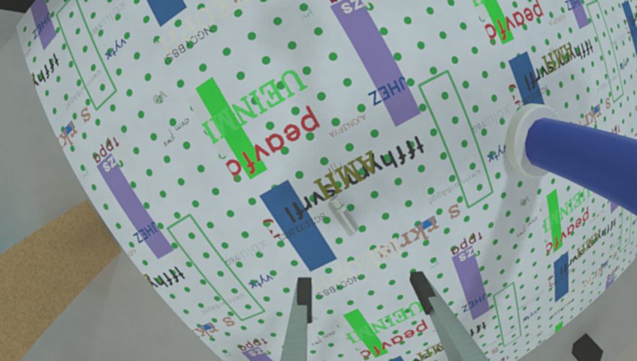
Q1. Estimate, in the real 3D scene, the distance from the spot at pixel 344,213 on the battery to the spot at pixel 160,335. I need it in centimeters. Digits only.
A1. 176.1

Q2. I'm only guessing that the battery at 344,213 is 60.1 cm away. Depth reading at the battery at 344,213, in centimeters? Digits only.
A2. 30.7

